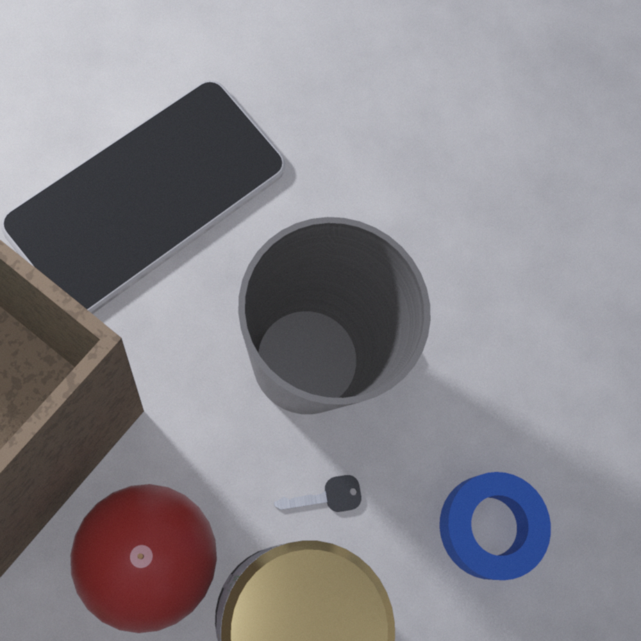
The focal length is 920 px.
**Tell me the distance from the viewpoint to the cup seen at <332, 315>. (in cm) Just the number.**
52.7

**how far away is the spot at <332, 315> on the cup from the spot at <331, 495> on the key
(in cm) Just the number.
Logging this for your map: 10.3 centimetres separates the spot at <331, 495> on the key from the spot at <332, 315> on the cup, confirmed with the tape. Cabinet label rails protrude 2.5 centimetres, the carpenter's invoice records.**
10.3

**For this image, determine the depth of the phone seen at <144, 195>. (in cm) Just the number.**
53.9

